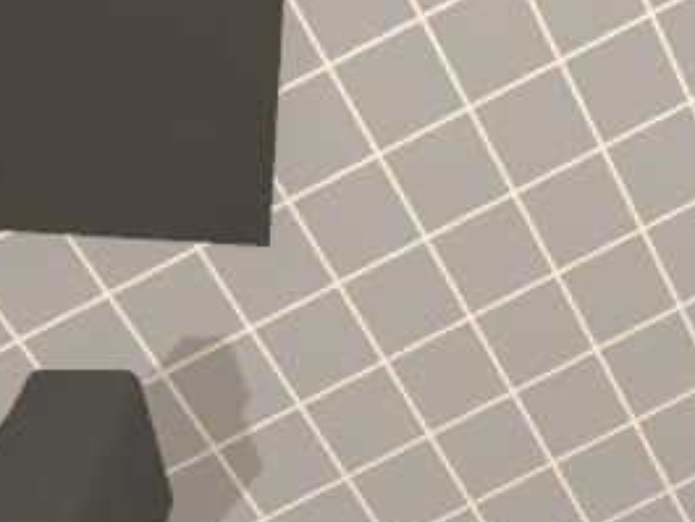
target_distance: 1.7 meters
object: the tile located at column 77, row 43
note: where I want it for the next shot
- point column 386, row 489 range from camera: 0.297 meters
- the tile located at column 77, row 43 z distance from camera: 0.25 meters
